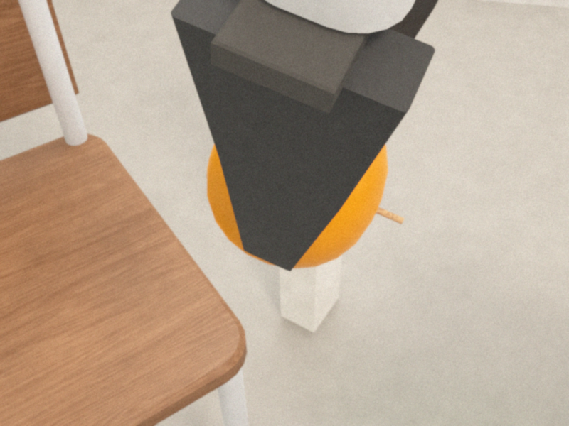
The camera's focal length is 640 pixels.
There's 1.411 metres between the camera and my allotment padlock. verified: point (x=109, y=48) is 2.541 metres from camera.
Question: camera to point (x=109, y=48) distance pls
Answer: The stated value is 2.541 metres.

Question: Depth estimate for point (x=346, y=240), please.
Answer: 0.304 metres.

